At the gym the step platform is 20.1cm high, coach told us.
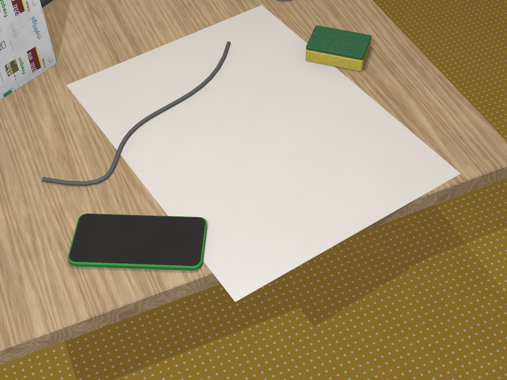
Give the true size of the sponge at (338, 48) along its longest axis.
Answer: about 9cm
